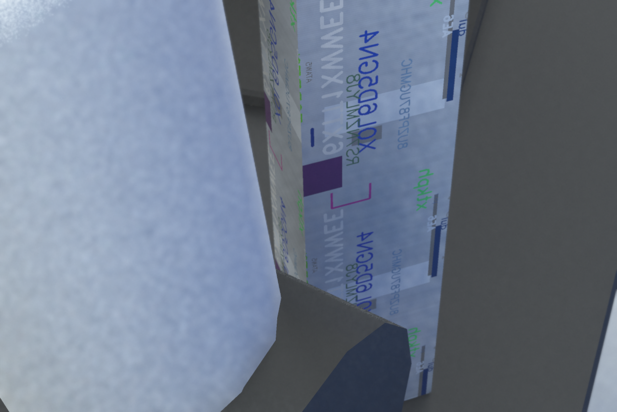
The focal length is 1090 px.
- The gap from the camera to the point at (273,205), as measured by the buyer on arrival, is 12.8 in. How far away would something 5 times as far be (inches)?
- 64 in.
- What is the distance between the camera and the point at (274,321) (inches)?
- Roughly 8.6 in.
